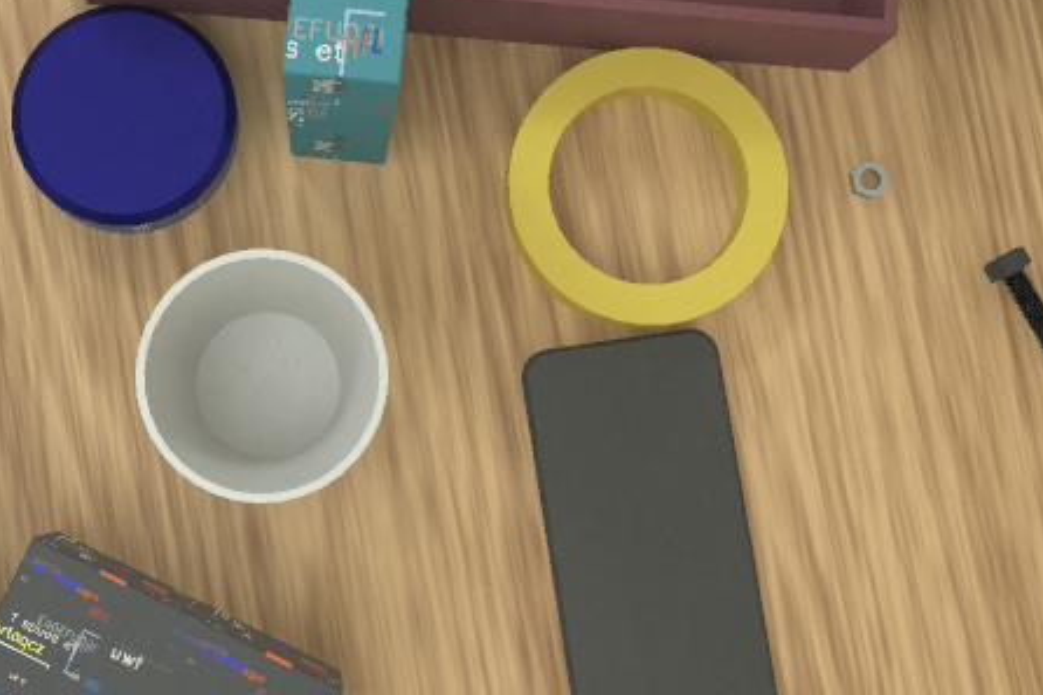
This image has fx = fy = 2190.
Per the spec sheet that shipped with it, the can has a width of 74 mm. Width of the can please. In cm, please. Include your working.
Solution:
Physical size ≈ 7.4 cm, as given
No estimate is needed, so the answer is 7.4 cm.
